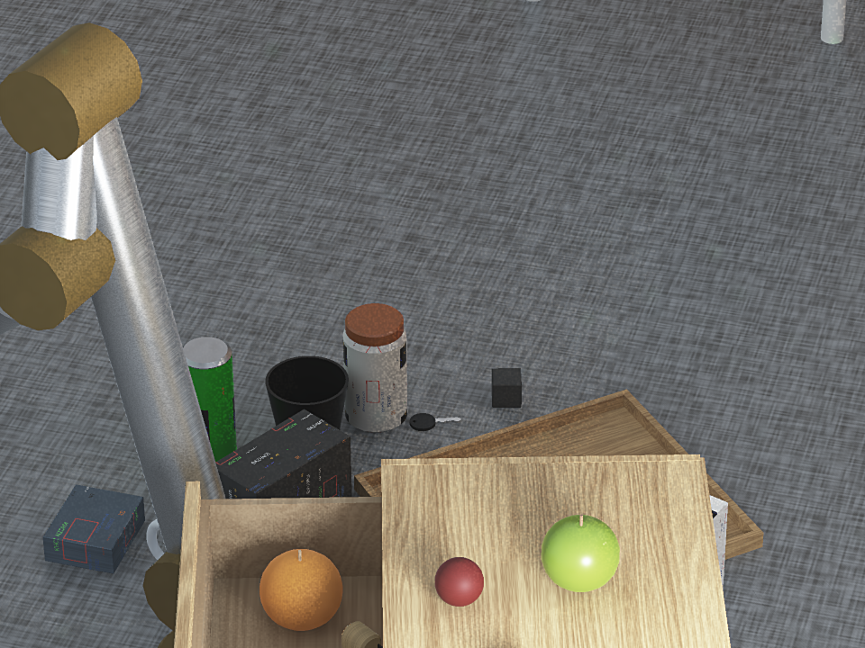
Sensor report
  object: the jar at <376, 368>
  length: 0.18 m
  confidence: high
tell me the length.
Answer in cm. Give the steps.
Physical size ≈ 18.0 cm (your figure)
No estimate is needed, so the answer is 18.0 cm.
